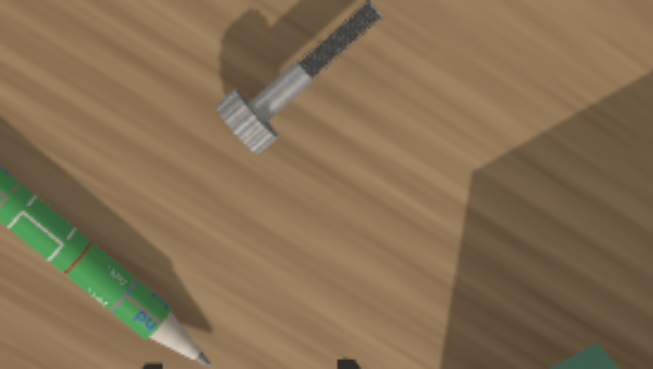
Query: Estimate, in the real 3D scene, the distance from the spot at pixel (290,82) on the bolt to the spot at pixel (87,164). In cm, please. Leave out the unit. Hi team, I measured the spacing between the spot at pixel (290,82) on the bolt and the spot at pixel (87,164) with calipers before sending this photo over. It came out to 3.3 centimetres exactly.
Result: 3.3
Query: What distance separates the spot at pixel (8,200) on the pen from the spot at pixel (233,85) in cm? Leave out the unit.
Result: 3.6
